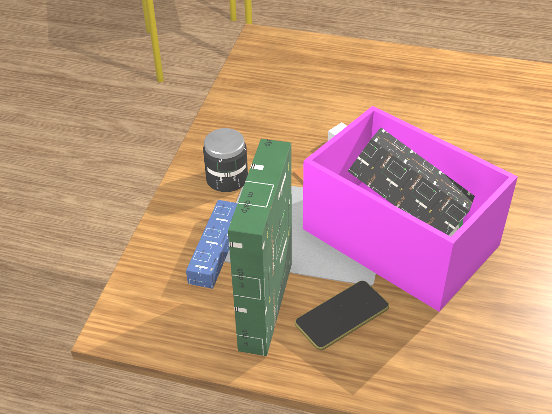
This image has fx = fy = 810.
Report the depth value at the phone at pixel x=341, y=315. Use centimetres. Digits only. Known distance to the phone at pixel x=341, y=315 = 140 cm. 140
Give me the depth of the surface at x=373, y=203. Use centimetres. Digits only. 136.9
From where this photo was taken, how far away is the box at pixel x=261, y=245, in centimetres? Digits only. 115.9
